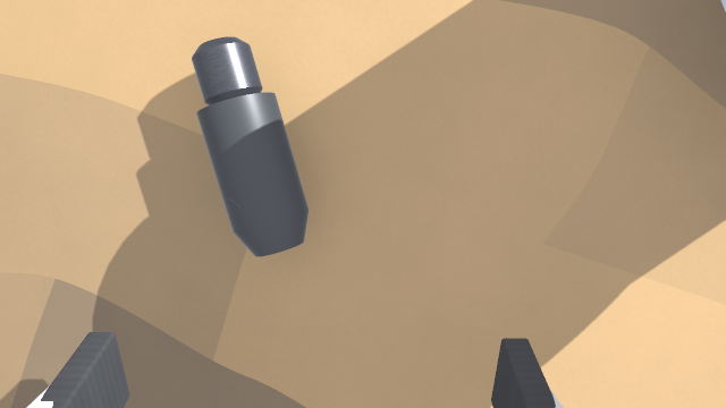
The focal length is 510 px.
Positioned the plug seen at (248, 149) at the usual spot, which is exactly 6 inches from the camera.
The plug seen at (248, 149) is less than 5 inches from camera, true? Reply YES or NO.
NO.
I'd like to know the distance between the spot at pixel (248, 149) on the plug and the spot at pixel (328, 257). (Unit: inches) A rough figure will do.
2
